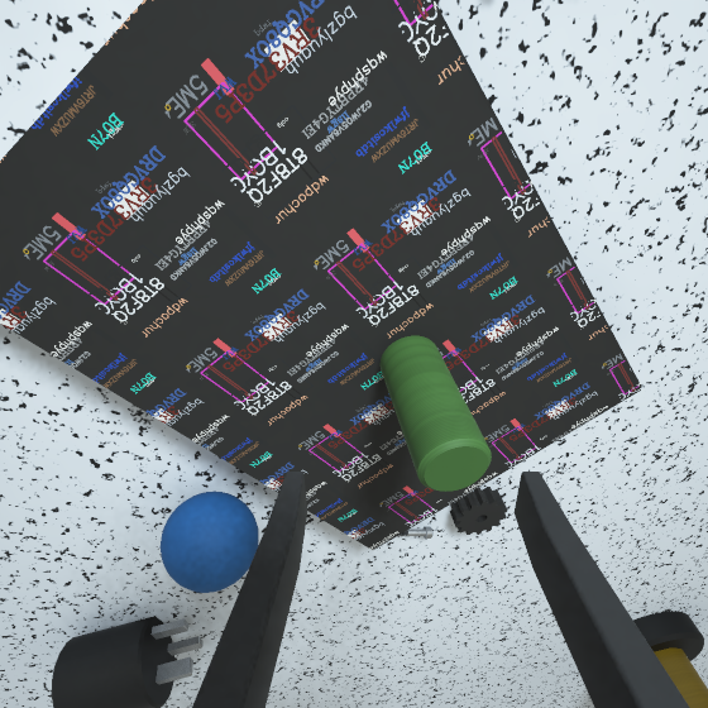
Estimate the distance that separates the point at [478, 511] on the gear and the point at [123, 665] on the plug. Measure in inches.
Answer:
7.7 inches
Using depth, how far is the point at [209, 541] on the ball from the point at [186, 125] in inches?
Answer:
6.1 inches
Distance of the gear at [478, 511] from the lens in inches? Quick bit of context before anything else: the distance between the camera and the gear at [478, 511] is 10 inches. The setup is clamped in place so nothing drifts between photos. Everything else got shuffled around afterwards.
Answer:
10 inches
